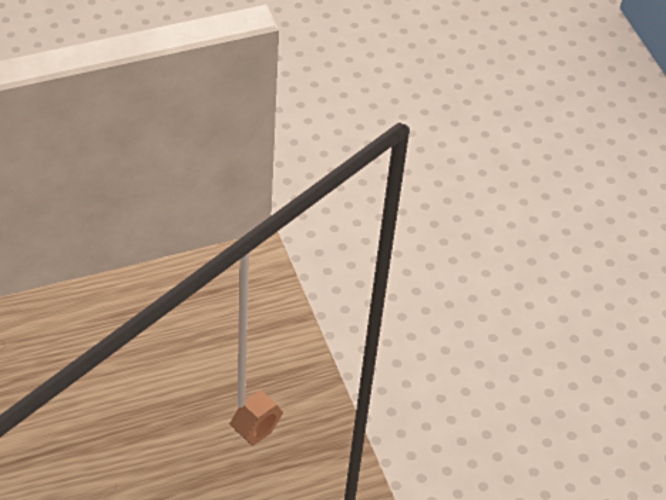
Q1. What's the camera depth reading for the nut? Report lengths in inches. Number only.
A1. 24.1

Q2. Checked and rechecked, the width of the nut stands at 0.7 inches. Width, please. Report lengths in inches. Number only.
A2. 0.7

